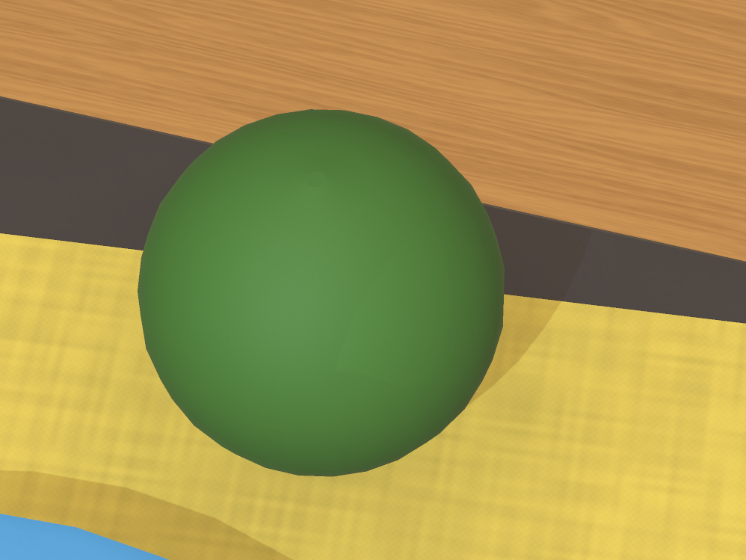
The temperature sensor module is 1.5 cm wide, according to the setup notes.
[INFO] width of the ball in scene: 6.5 cm
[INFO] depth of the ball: 55.1 cm
